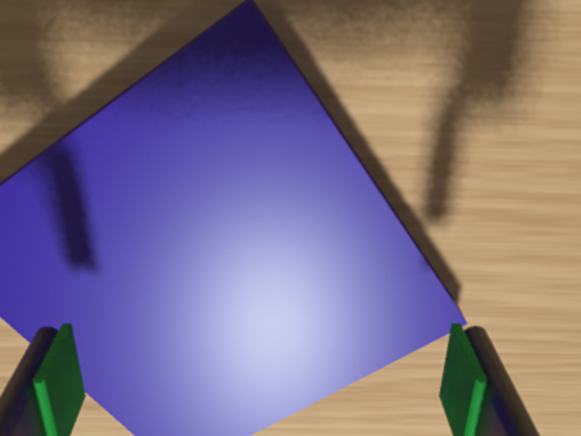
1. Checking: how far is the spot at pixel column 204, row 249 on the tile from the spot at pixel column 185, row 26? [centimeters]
4.6 cm
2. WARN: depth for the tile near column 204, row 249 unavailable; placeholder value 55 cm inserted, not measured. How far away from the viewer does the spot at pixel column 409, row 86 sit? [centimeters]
11.9 cm
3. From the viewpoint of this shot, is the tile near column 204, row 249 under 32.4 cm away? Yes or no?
yes
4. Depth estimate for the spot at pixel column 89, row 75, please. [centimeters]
11.5 cm
